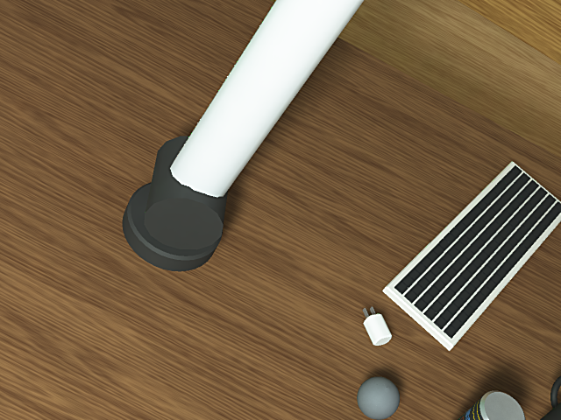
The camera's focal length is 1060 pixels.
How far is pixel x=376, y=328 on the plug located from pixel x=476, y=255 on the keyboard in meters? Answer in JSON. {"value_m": 0.27}
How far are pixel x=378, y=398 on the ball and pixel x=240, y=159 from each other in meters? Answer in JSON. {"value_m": 0.36}
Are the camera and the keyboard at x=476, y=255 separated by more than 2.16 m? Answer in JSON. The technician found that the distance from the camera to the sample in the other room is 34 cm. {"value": false}
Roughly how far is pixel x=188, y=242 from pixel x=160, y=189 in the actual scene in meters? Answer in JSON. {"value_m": 0.09}
